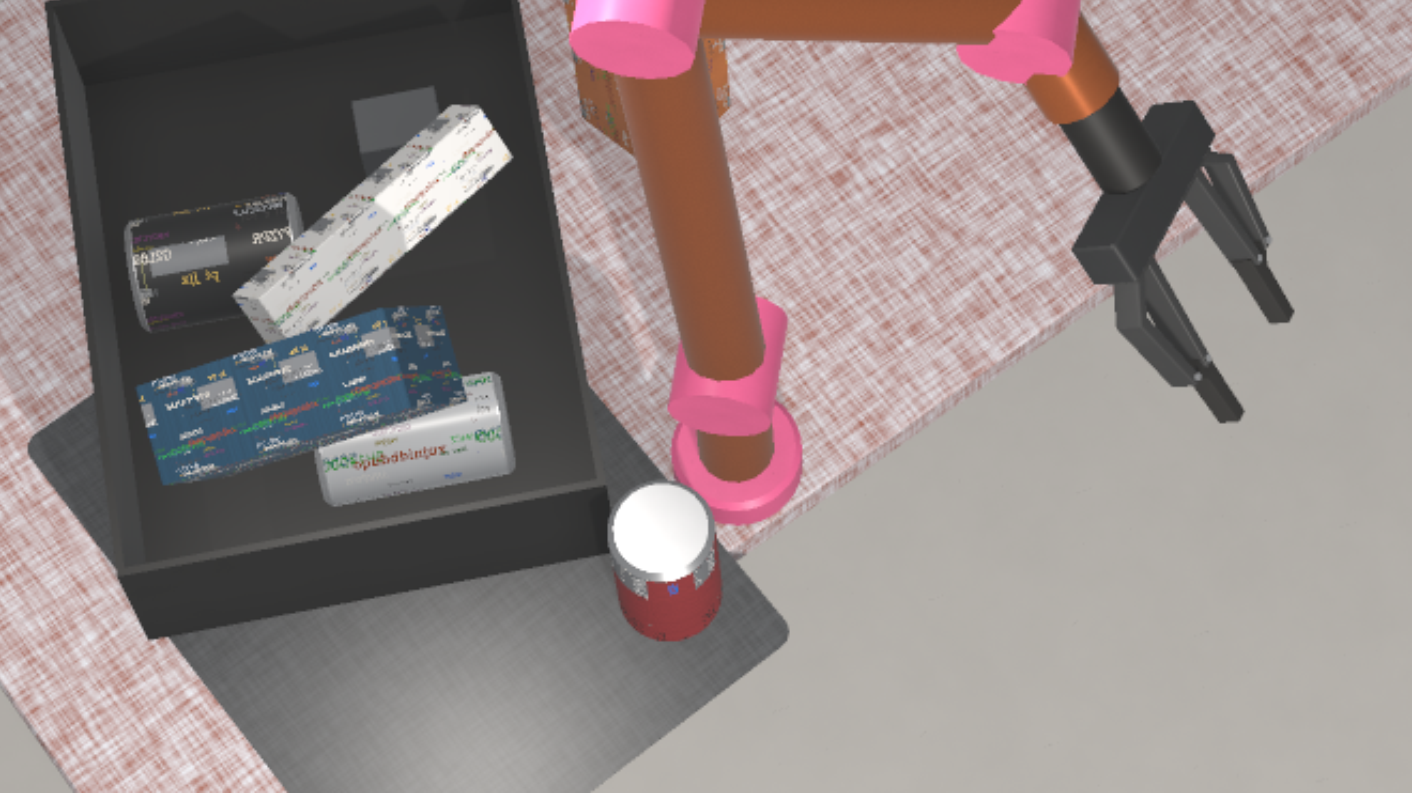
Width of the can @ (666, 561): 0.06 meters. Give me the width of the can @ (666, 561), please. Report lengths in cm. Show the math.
Real size = 6.0 cm (your figure)
Answer: 6.0 cm
